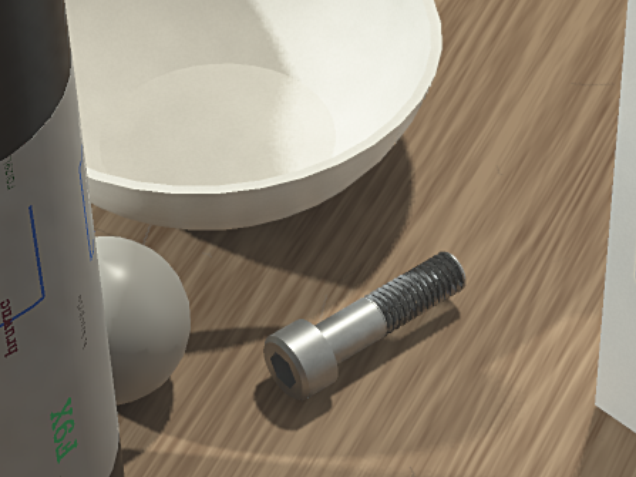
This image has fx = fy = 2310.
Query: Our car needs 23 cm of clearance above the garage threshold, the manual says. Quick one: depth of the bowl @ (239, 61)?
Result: about 68.6 cm
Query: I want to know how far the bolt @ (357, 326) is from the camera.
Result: about 59.2 cm
